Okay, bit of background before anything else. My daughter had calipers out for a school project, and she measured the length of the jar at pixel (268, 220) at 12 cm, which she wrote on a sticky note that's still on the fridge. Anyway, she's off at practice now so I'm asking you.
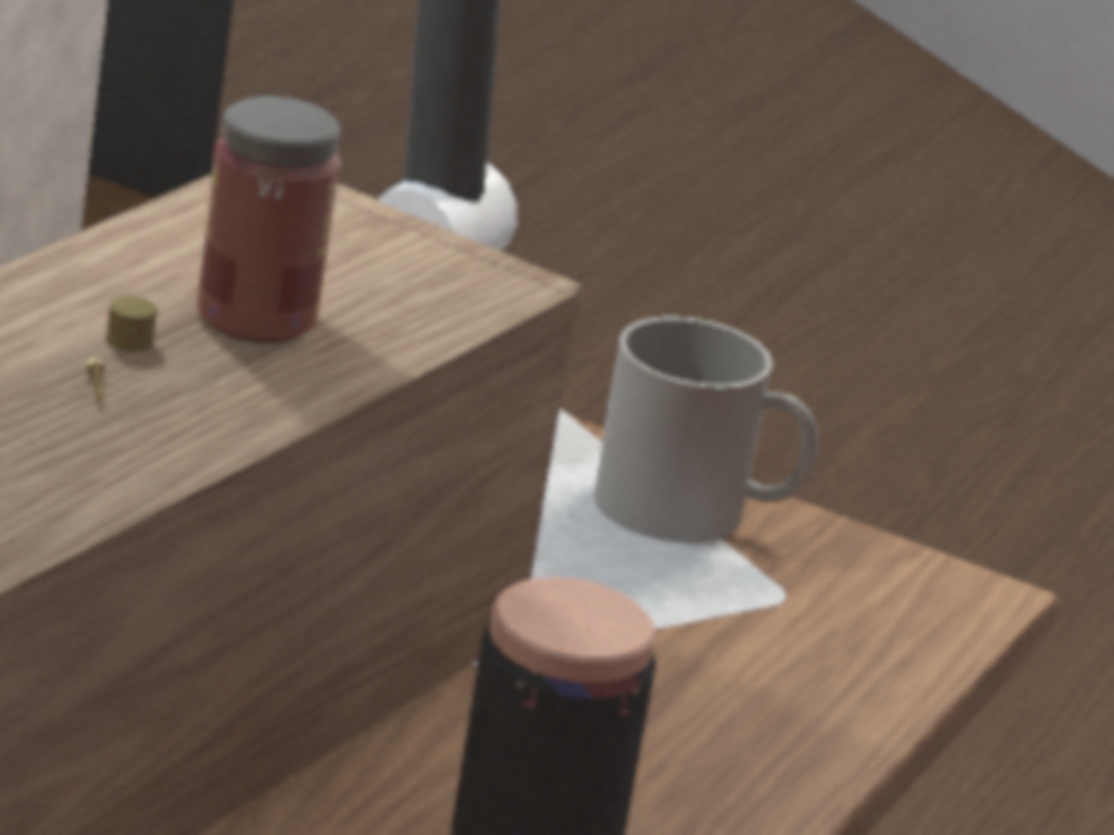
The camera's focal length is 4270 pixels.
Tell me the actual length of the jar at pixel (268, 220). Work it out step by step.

True size = 12.0 cm (from the question)
So the length is 12.0 cm.
